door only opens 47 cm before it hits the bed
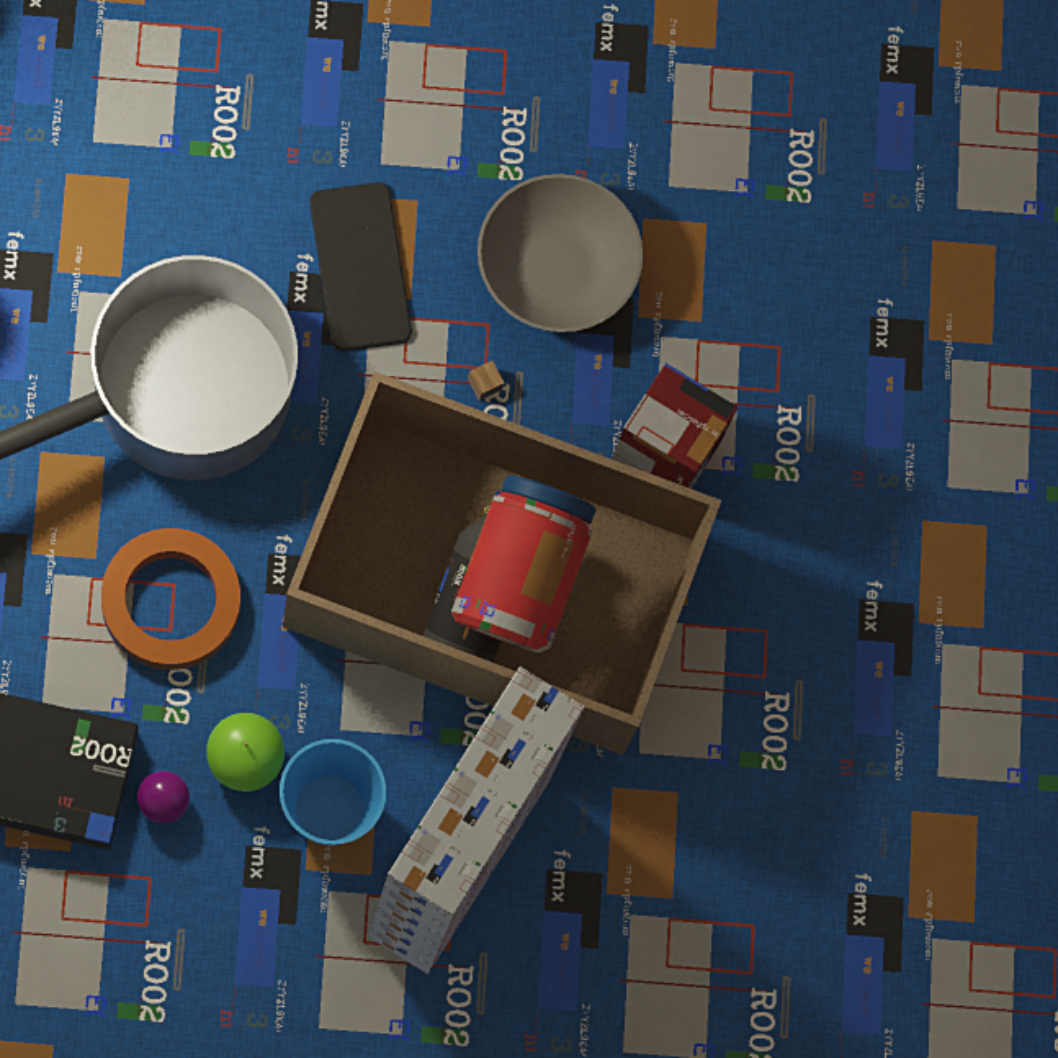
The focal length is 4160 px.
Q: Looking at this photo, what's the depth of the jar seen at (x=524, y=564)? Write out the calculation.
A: Actual span: about 12.9 cm
Endpoints: (497, 639), (553, 487)
Span in the image = sqrt((553 - 497)^2 + (639 - 487)^2) = 162 px
Distance from the camera = focal length * actual span / span in the image = 4160 * 12.9 / 162 = 331.3 cm
